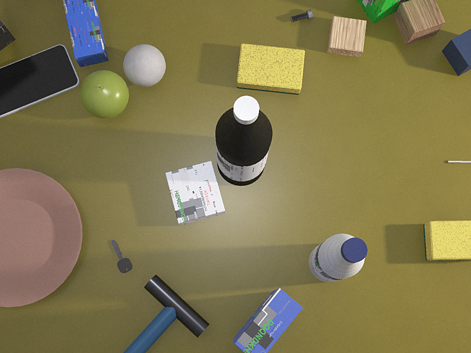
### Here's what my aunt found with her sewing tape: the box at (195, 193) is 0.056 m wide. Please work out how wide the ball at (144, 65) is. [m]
The physical width of the ball at (144, 65) comes out to 0.05 m.

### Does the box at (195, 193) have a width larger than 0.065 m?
No

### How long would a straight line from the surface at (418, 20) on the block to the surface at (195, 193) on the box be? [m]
A straight line from the surface at (418, 20) on the block to the surface at (195, 193) on the box would be 0.342 m long.

